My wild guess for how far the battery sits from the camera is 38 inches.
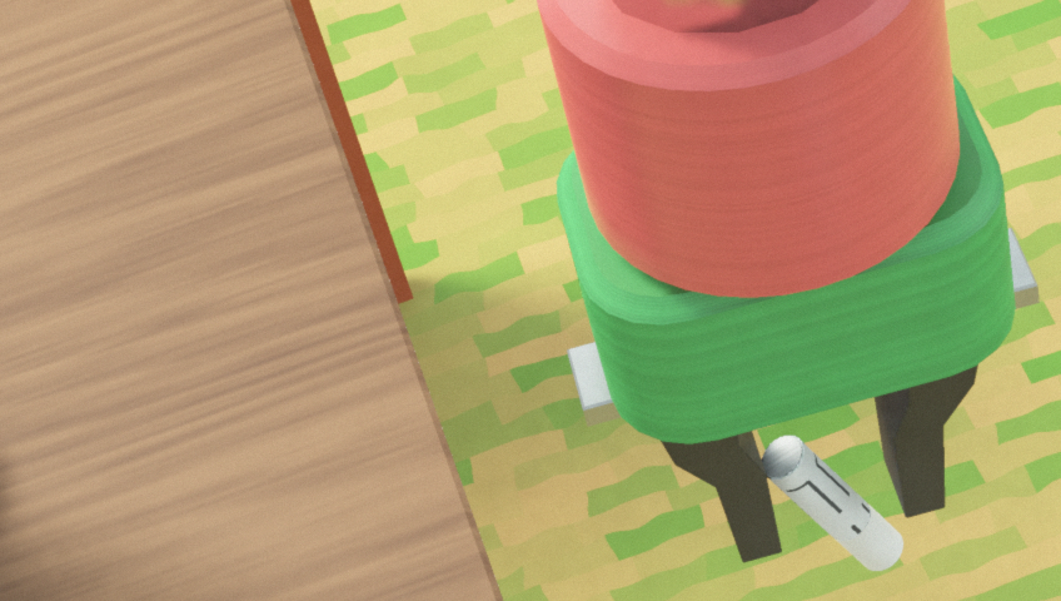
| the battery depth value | 23 inches |
